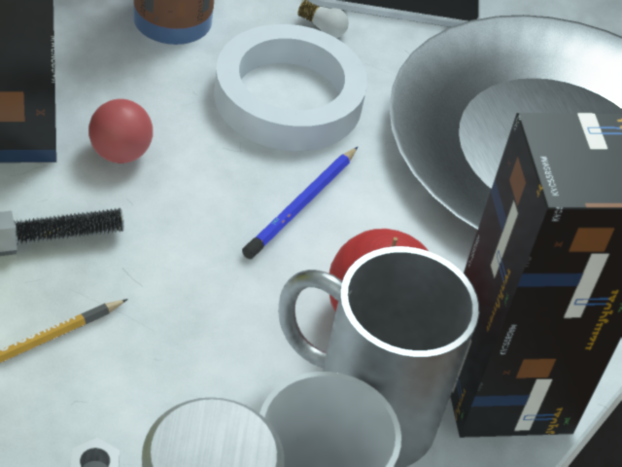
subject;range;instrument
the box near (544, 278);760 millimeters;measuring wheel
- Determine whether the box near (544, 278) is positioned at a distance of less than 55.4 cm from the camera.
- no
